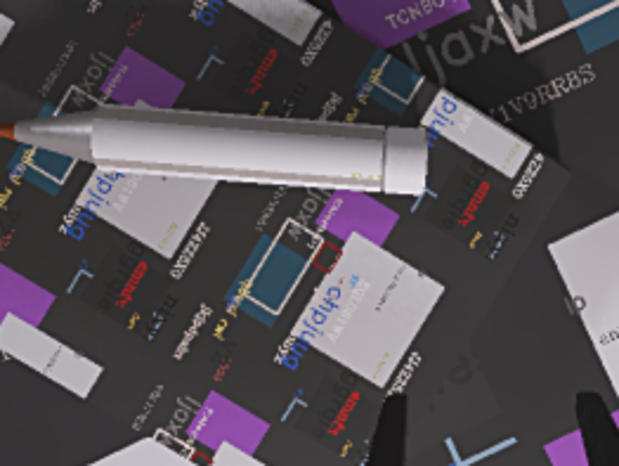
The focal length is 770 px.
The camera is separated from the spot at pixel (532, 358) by 22cm.
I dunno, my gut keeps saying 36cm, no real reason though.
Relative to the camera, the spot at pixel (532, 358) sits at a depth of 22cm.
